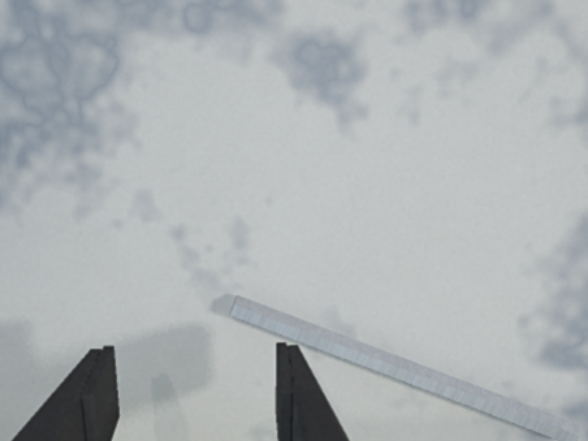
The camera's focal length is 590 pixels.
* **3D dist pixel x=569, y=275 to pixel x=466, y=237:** 23 mm
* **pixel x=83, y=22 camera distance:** 117 mm
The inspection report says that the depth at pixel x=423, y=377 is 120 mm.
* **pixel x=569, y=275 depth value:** 116 mm
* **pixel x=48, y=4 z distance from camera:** 109 mm
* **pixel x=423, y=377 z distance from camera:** 120 mm
